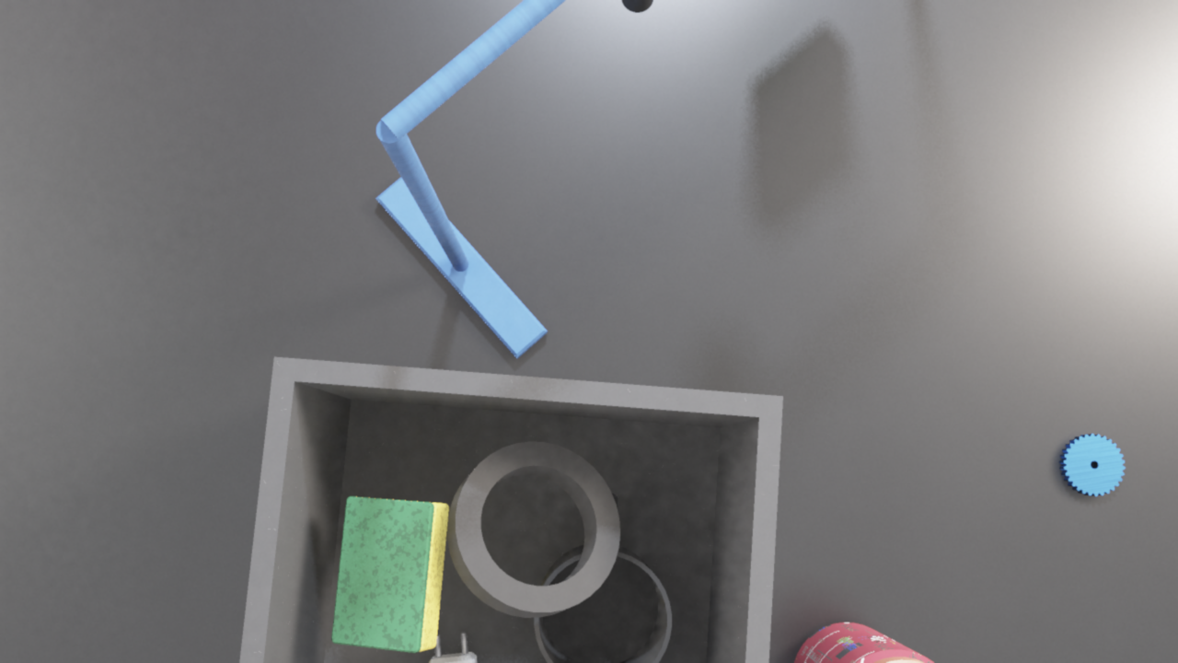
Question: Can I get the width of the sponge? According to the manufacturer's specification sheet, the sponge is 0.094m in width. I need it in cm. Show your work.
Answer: Real span = 9.4 cm, as given
No estimate is needed, so the answer is 9.4 cm.
